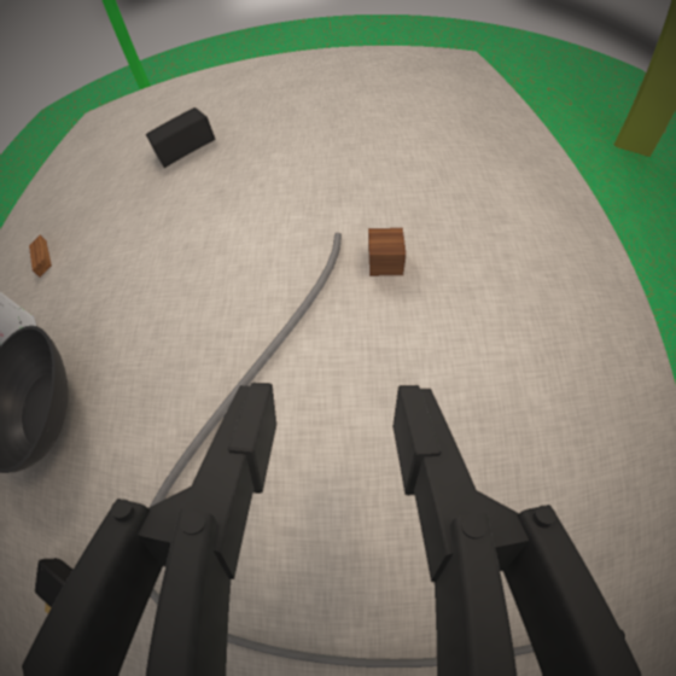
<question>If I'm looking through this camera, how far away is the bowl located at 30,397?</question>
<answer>201 mm.</answer>
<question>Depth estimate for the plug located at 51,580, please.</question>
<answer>124 mm.</answer>
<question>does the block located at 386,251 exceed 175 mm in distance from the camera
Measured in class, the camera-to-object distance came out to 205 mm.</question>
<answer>Yes.</answer>
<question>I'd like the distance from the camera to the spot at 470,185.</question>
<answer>260 mm.</answer>
